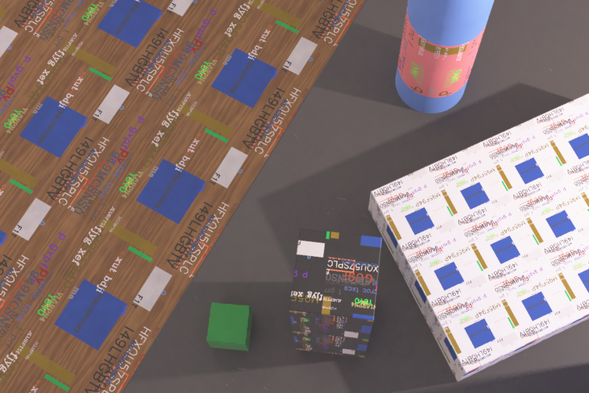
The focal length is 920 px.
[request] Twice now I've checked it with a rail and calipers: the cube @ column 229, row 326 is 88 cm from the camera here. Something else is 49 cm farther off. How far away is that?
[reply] 137 cm
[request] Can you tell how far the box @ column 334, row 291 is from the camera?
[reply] 73.8 cm
